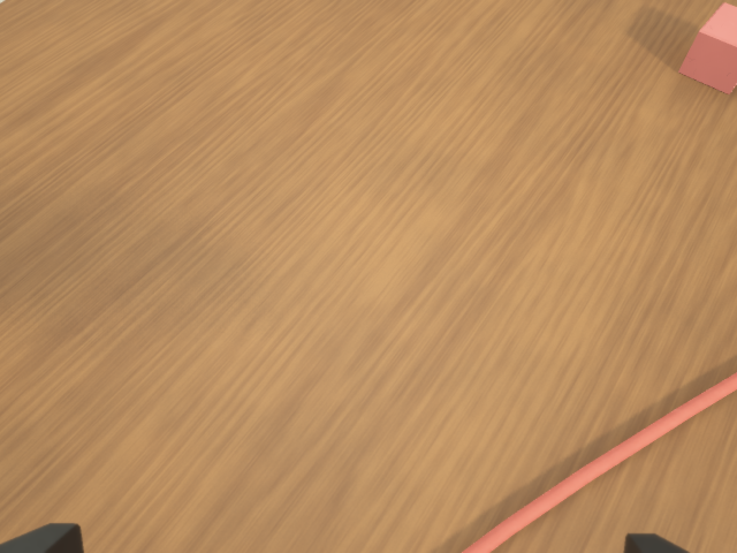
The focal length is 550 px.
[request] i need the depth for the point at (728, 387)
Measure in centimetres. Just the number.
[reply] 22.2
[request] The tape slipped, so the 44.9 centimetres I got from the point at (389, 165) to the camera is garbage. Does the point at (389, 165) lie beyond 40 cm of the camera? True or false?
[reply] False.
